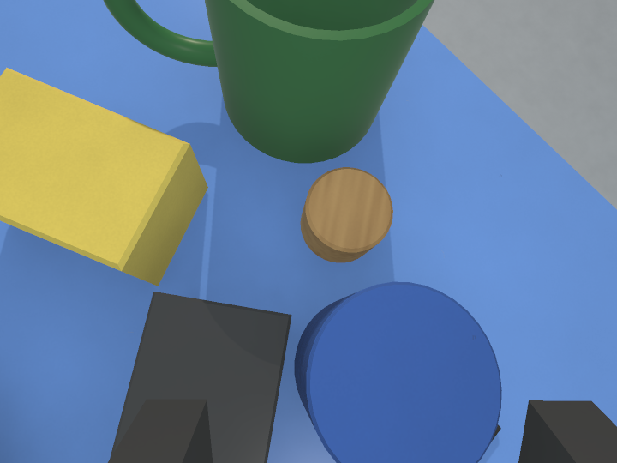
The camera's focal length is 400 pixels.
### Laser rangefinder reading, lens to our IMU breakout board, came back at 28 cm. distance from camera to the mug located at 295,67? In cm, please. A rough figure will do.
11 cm

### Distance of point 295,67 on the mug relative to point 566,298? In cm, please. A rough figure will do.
15 cm

